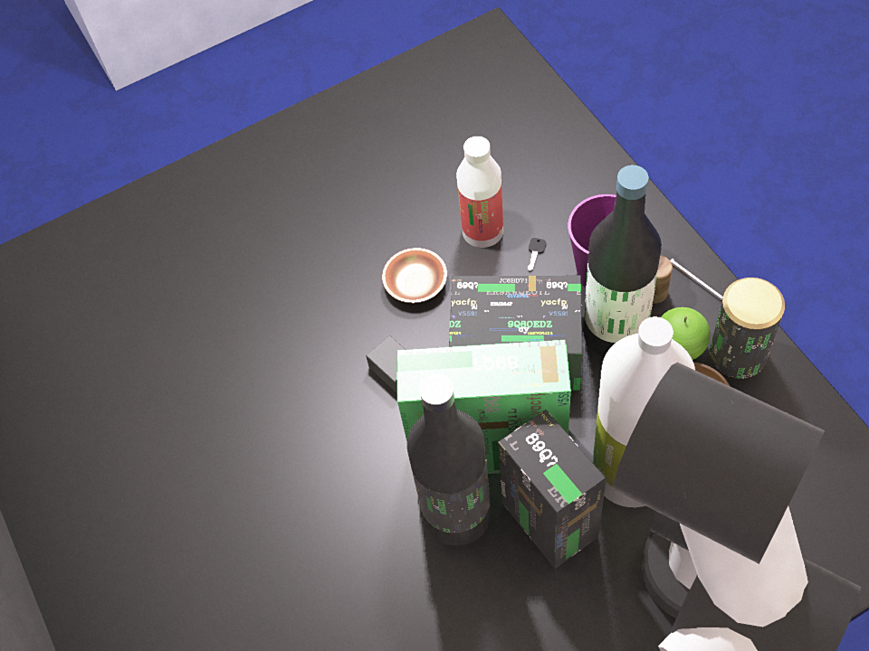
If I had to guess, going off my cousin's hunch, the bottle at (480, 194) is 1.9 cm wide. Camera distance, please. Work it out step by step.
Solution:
Actual span ≈ 5.1 cm
Opposite edges: (458, 193), (500, 190)
Span in pixels = √((500 - 458)² + (193 - 190)²) = 42 px
Focal length ≈ 1140 px
Depth = focal length · actual span / span in pixels = 1140 · 5.1 / 42 = 138.4 cm
